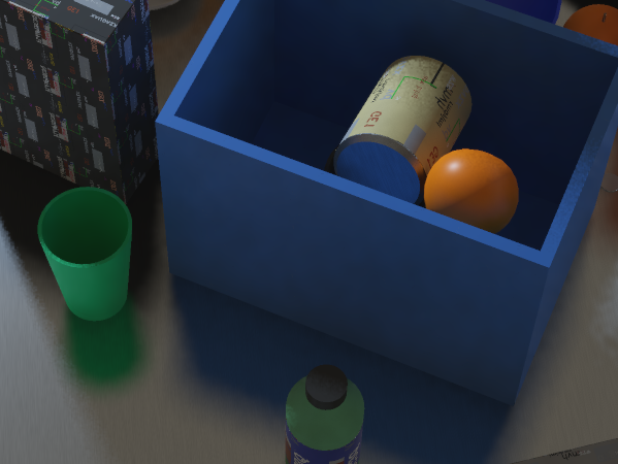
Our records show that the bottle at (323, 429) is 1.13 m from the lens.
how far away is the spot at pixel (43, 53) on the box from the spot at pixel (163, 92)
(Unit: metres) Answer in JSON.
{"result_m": 0.18}
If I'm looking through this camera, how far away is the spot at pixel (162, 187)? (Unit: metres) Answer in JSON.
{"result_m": 1.19}
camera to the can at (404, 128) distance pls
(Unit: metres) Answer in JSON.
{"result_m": 1.14}
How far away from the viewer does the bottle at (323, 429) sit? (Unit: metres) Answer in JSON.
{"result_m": 1.13}
